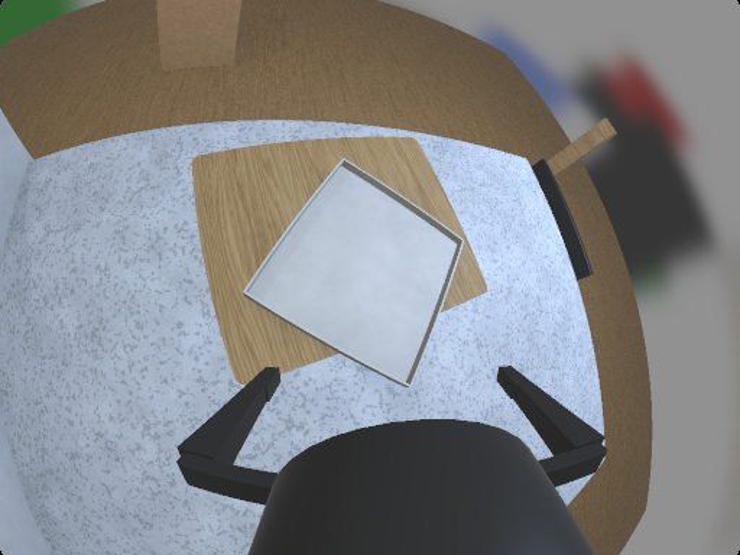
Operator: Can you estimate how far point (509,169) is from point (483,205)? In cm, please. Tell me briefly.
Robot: About 19.9 cm.
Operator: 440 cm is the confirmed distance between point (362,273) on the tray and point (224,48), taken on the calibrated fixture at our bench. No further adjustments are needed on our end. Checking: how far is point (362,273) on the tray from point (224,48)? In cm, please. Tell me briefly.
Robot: 440 cm
